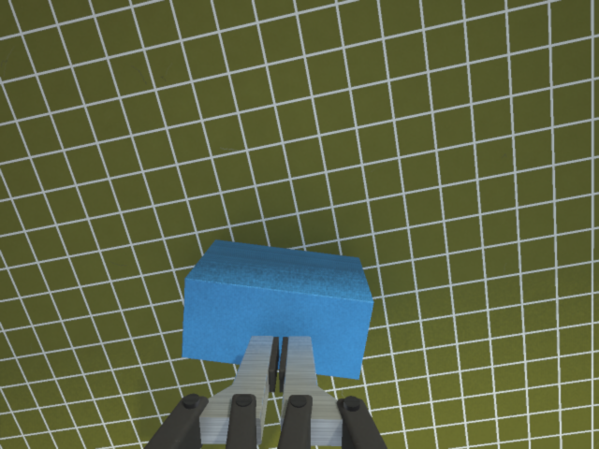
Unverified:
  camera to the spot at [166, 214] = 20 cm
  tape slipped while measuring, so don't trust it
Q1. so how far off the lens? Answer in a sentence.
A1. The distance from the camera to the spot at [166, 214] is 19.5 cm.

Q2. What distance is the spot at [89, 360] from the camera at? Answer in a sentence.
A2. The range from the camera to the spot at [89, 360] is 22 cm.

